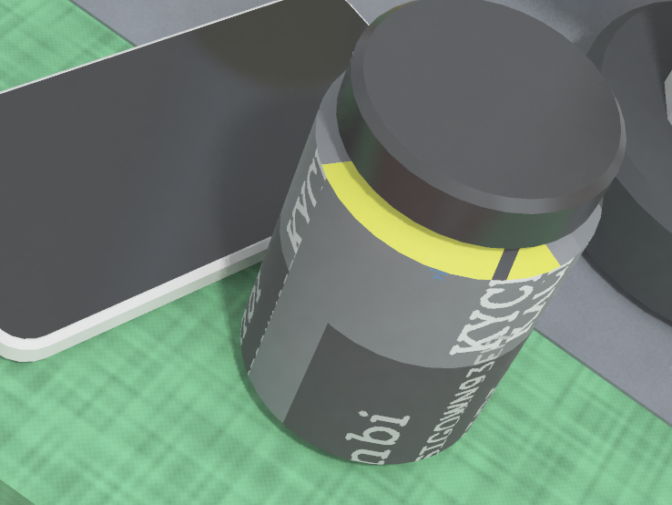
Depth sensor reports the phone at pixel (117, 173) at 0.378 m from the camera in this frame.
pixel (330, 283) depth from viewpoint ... 0.31 m
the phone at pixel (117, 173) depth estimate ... 0.378 m
